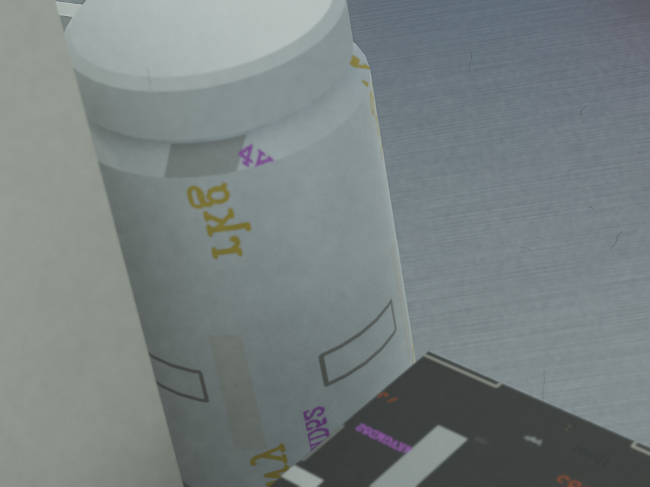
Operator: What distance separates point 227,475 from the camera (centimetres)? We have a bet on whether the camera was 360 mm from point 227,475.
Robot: Roughly 40.1cm.
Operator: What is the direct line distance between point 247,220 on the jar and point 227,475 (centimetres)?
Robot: Roughly 6.9cm.
